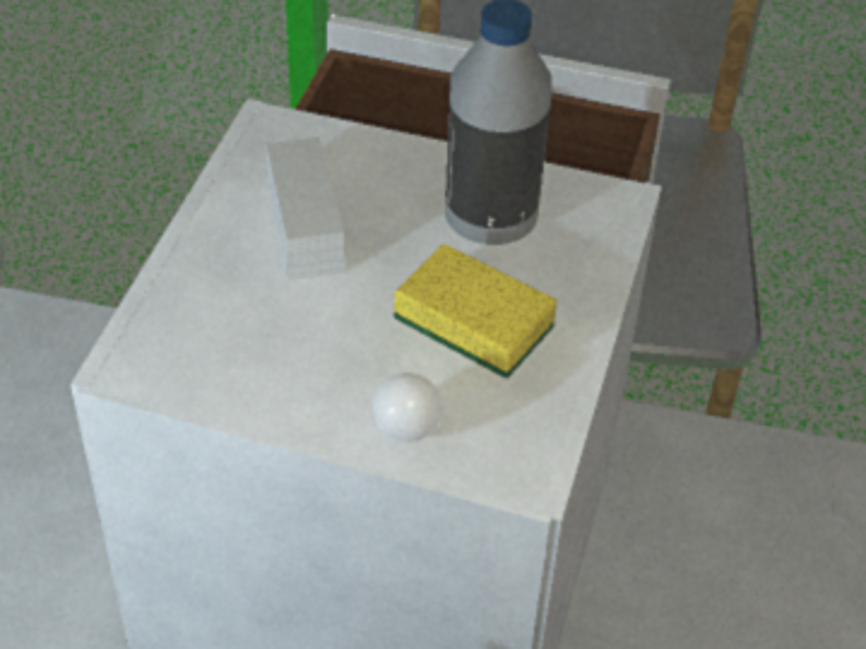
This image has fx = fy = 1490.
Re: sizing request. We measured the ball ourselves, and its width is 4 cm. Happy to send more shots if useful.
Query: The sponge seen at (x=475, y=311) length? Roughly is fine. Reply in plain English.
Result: Along its longest axis, the sponge seen at (x=475, y=311) measures 9 cm.
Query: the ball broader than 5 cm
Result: no
